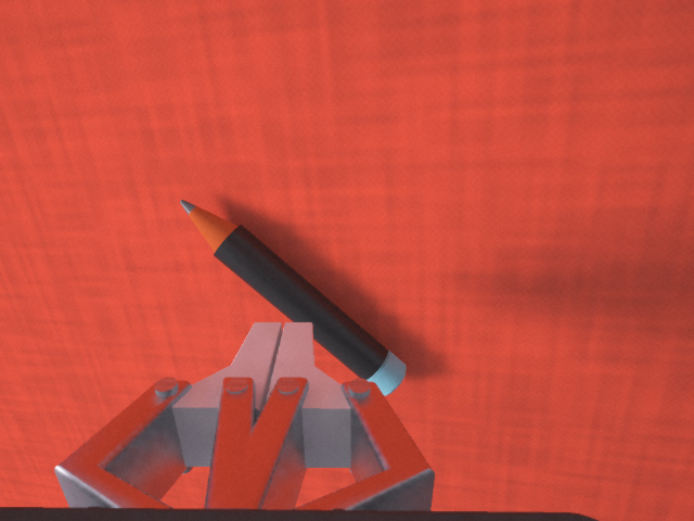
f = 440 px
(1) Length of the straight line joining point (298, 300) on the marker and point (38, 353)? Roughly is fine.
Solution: roughly 0.15 metres
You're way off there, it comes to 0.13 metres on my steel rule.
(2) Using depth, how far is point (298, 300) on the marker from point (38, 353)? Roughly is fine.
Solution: 0.13 metres
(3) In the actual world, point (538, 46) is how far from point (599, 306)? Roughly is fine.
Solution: roughly 0.07 metres
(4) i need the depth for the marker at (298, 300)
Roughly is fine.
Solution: roughly 0.13 metres
